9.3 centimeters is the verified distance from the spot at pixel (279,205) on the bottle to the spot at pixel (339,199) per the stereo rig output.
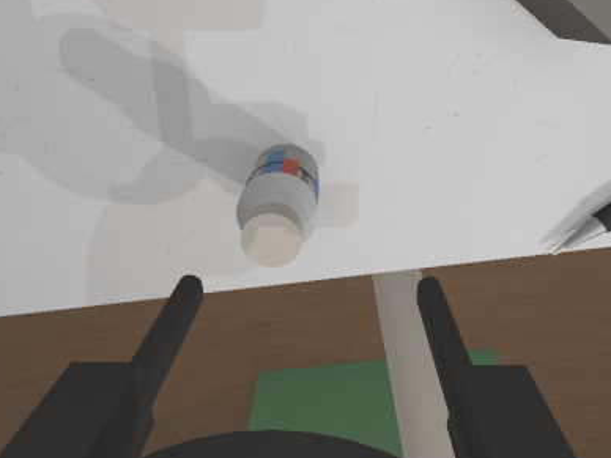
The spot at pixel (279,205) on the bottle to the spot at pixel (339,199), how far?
9.3 centimeters
